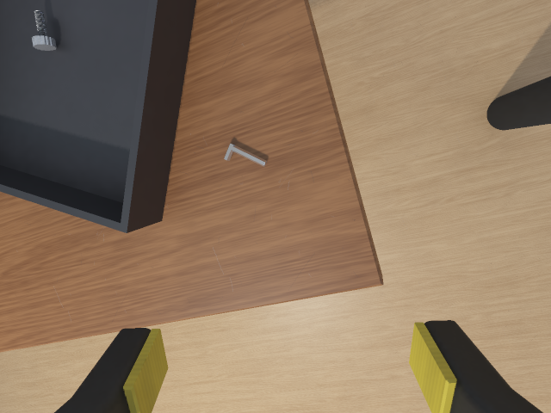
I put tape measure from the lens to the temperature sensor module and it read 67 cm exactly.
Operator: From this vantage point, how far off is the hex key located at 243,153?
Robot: 30.2 cm
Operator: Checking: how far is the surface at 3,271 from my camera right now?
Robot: 40.9 cm
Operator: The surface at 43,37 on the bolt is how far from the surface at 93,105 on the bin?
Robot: 7.2 cm
